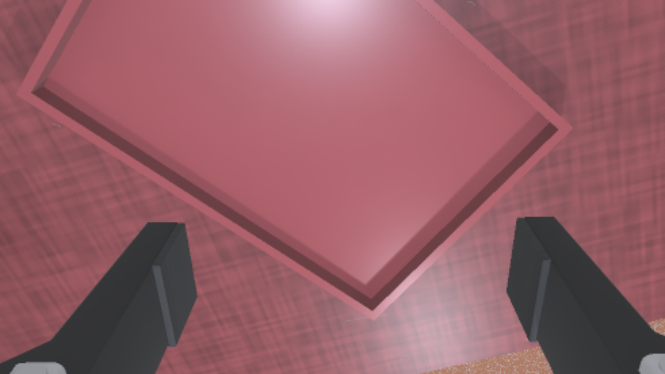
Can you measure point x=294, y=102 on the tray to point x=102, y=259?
14 centimeters

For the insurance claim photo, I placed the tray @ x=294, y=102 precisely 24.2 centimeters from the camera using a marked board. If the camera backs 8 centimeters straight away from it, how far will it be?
32.2 centimeters

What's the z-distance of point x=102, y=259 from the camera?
28.4 centimeters

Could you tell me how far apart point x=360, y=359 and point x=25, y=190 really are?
20.9 centimeters

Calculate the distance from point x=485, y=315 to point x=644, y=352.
23.7 centimeters

